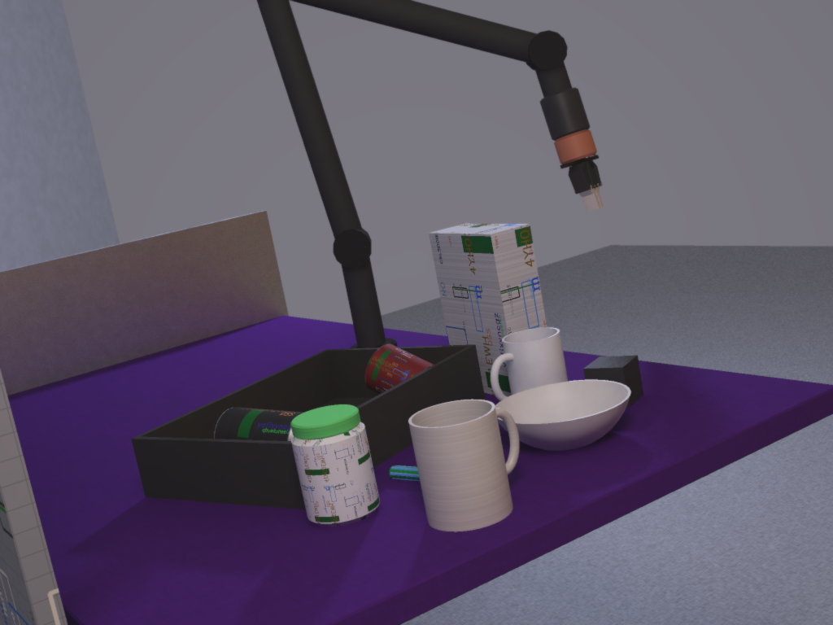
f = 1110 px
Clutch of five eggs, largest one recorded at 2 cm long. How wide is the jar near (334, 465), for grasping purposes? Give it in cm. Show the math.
Depth ≈ 112.5 cm
Edges: (297, 473), (370, 458)
Span in pixels = √((370 - 297)² + (473 - 458)²) = 75 px
Actual span = depth · span in pixels / focal length = 112.5 · 75 / 1110 = 7.6 cm
